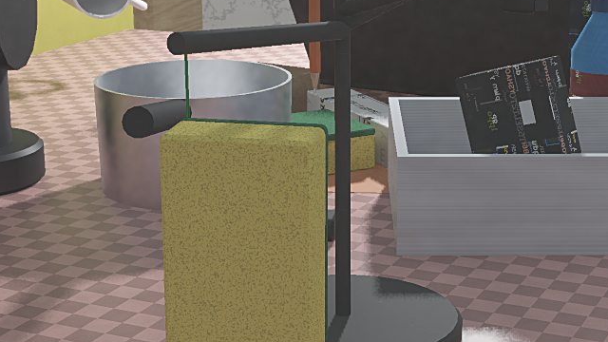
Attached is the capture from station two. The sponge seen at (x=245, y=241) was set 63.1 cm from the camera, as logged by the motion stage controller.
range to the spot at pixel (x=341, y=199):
80.8 cm
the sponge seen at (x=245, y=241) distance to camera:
63.1 cm
